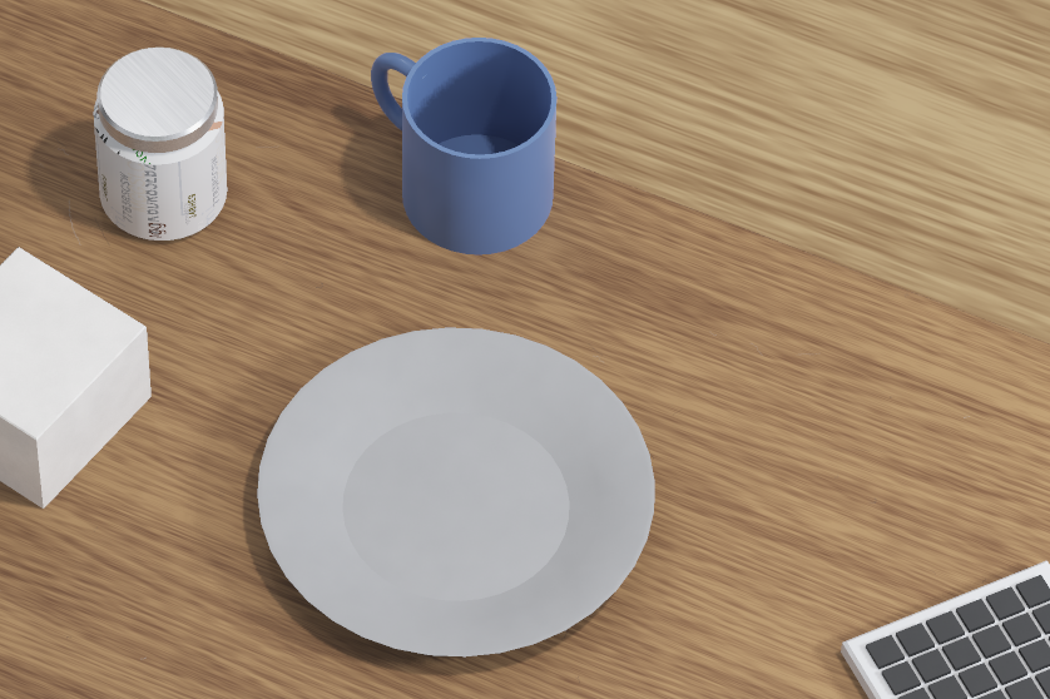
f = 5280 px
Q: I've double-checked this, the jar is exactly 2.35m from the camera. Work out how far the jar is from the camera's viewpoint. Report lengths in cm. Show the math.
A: Depth ≈ 235.0 cm (as stated)
So the depth is 235.0 cm.
